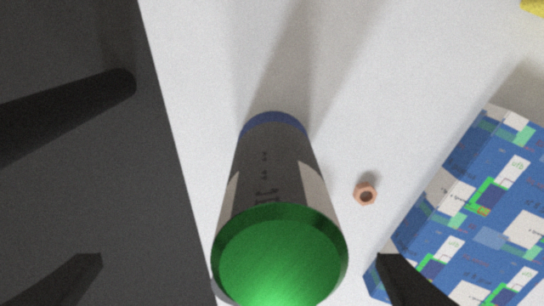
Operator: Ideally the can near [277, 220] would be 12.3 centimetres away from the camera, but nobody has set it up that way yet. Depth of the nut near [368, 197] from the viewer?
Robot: 25.8 centimetres
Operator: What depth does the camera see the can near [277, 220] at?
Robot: 11.1 centimetres
